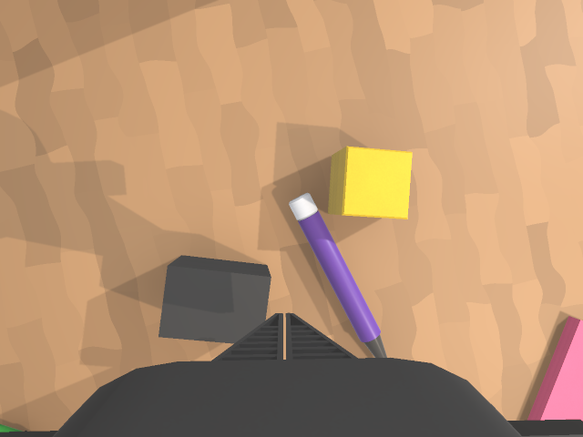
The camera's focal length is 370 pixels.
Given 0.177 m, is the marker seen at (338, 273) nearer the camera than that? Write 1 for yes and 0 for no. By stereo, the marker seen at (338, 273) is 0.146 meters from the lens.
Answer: 1.
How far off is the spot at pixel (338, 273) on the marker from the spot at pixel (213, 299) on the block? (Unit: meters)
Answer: 0.05
